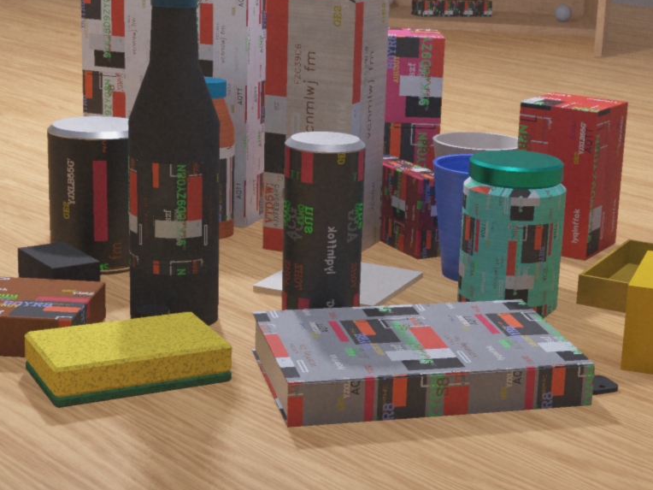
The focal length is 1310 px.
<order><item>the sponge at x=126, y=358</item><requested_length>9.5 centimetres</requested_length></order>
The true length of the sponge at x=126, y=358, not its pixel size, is 11.9 centimetres.
